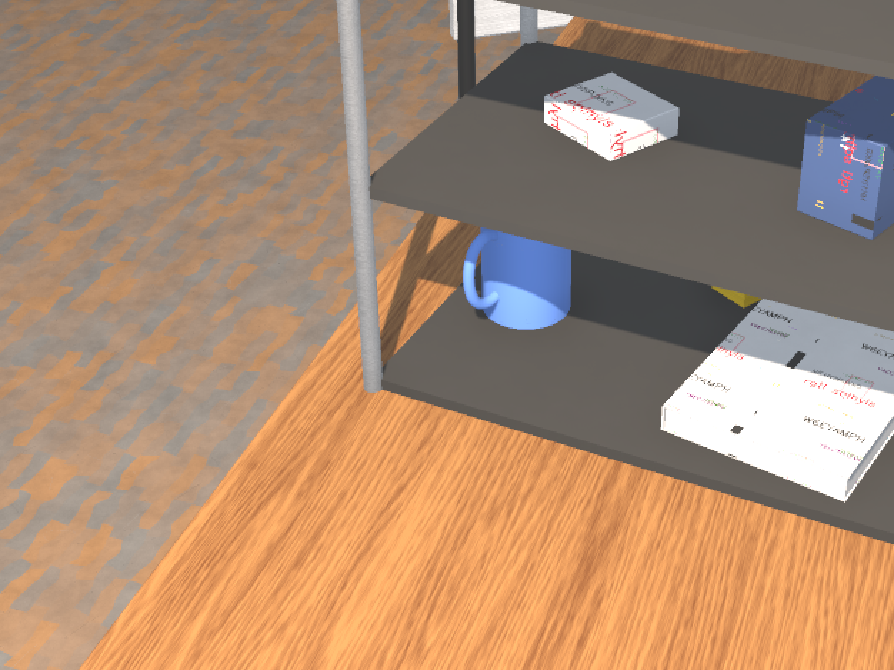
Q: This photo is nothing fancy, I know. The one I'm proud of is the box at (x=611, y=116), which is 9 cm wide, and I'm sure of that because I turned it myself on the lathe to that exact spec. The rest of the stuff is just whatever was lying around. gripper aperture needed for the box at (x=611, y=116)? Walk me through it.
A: Real size = 9.0 cm, as given
There's nothing to calculate: the width is 9.0 cm.
